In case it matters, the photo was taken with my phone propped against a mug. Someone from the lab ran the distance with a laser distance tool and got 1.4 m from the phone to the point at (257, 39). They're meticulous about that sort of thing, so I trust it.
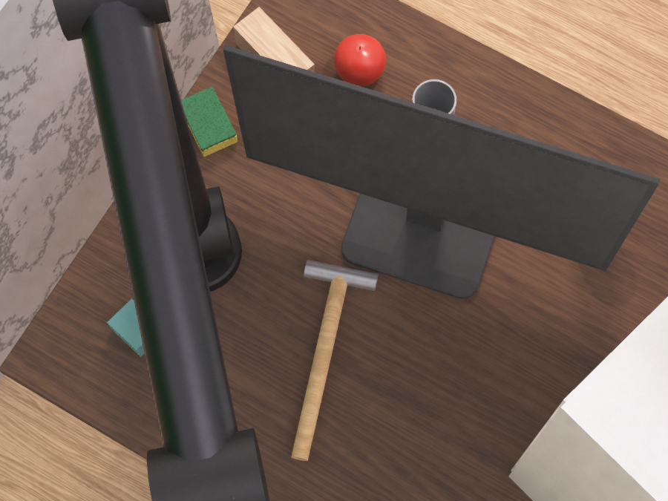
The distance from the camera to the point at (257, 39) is 1.4 m.
